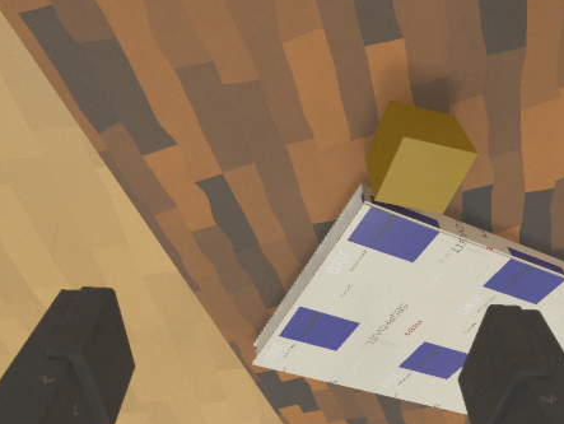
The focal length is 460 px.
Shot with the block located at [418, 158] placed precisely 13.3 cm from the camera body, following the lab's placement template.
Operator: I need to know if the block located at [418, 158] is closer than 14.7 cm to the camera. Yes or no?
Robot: yes
